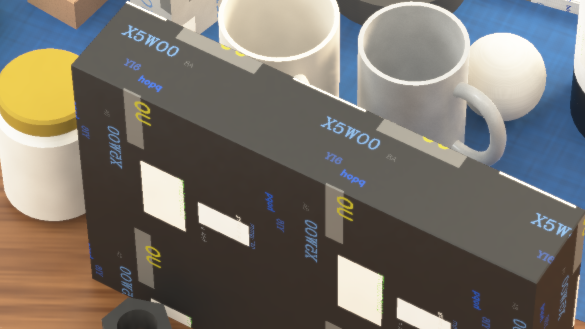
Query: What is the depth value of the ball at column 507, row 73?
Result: 180 cm
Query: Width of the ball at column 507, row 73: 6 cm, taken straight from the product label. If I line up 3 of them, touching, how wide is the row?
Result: 18 cm
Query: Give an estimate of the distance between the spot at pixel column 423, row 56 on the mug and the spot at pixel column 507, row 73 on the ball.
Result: 6 cm
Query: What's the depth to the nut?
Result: 187 cm
